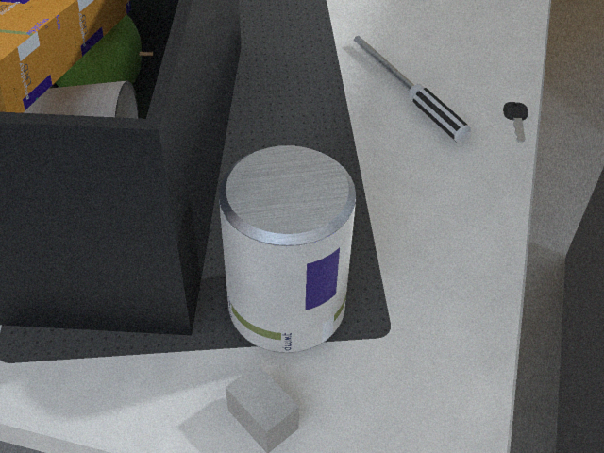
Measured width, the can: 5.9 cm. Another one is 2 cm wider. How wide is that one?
7.9 cm
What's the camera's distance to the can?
34 cm
